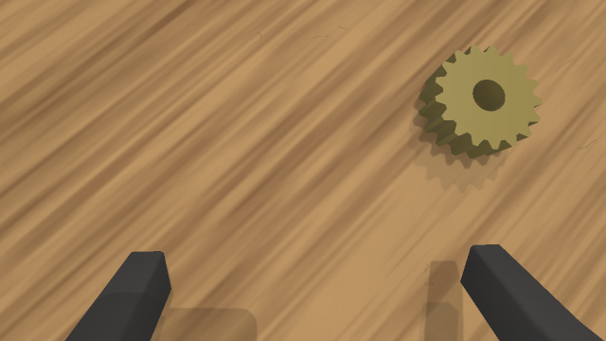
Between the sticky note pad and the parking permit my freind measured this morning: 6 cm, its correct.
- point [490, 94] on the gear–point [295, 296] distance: 10 cm
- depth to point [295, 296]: 10 cm
